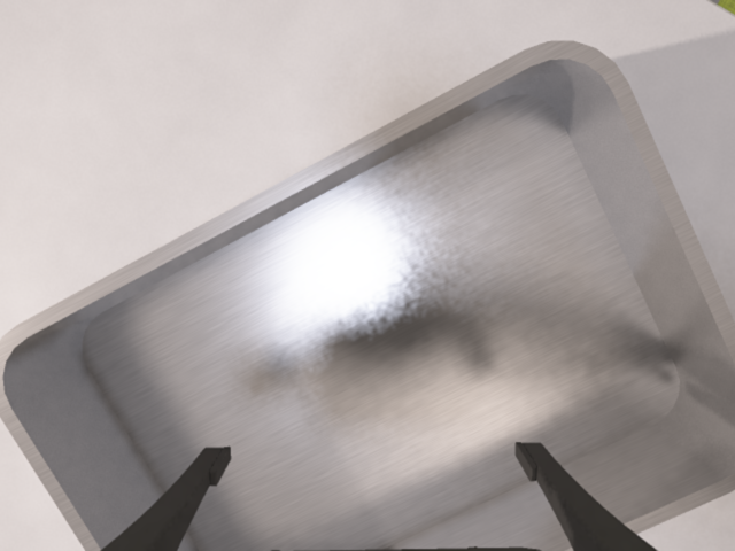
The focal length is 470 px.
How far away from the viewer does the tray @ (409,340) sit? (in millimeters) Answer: ~183 millimeters
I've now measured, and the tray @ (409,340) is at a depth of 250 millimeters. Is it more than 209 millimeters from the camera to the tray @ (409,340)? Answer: Yes
